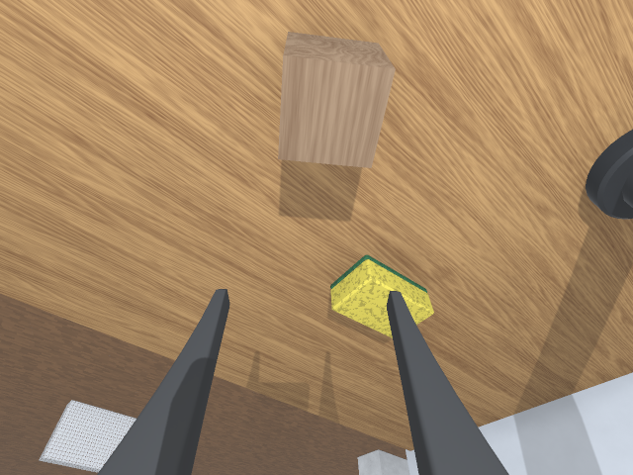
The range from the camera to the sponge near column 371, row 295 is 36.2 centimeters.
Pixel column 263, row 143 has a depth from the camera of 29.1 centimeters.
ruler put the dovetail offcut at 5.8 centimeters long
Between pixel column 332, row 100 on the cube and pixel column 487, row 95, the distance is 13.7 centimeters.
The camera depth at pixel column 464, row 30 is 24 centimeters.
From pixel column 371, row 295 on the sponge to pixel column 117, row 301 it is 29.5 centimeters.
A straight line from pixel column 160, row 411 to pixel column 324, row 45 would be 21.3 centimeters long.
